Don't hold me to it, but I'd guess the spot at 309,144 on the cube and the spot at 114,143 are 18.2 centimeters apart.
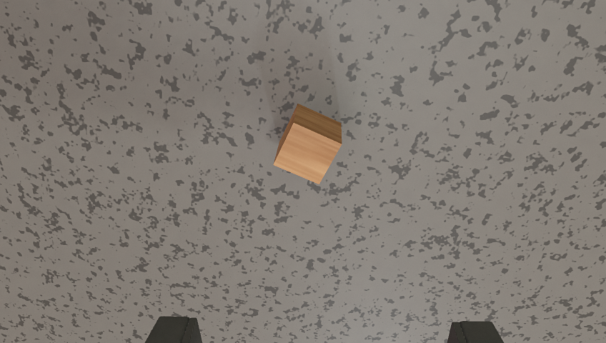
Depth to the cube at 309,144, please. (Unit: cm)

22.2

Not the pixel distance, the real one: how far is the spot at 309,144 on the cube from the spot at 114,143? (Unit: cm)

13.2

